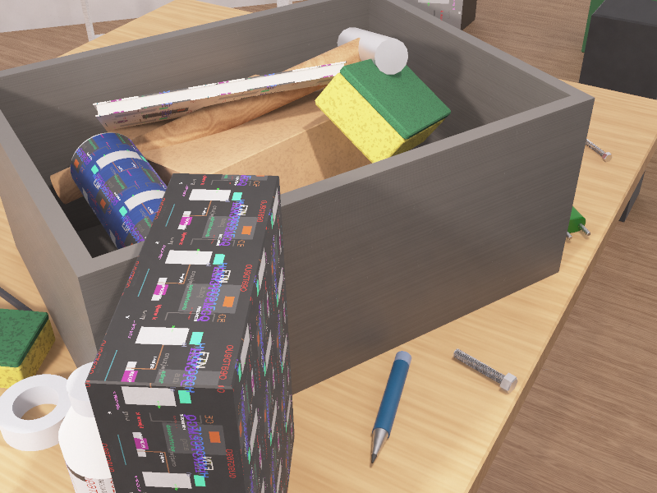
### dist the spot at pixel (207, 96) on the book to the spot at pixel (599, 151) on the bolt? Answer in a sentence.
As the crow flies, the spot at pixel (207, 96) on the book to the spot at pixel (599, 151) on the bolt is 474 millimeters.

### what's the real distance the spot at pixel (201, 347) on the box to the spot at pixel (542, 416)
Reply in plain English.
Straight-line distance, the spot at pixel (201, 347) on the box to the spot at pixel (542, 416): 1401 millimeters.

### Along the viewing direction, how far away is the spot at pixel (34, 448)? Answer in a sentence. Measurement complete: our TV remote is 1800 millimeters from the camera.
The spot at pixel (34, 448) is at a depth of 554 millimeters.

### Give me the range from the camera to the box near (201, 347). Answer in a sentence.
Seen from the camera, the box near (201, 347) lies at a depth of 326 millimeters.

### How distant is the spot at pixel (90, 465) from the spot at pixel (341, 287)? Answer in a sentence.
The spot at pixel (341, 287) and the spot at pixel (90, 465) are 207 millimeters apart.

